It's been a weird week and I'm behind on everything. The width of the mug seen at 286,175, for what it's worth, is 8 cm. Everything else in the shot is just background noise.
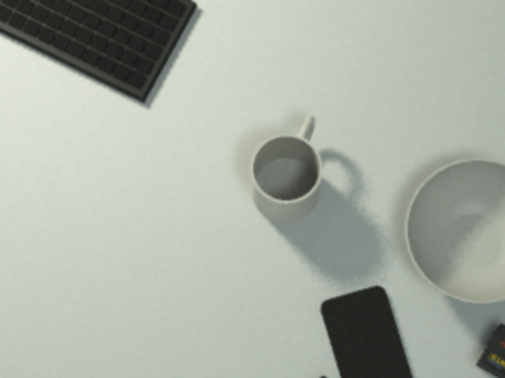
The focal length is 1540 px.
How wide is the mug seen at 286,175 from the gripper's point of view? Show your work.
Physical size = 8.0 cm, as given
There's nothing to calculate: the width is 8.0 cm.
